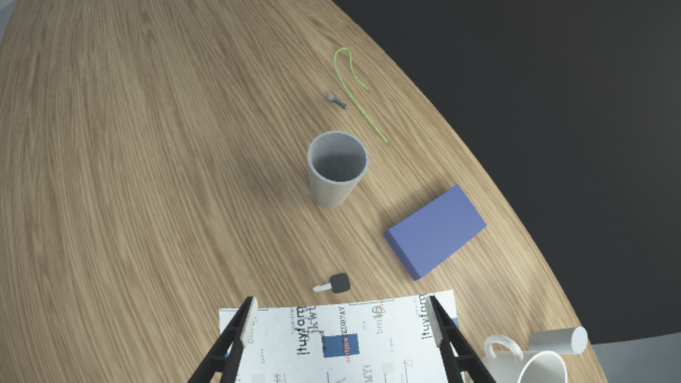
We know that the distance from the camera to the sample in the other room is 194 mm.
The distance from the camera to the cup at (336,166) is 396 mm.
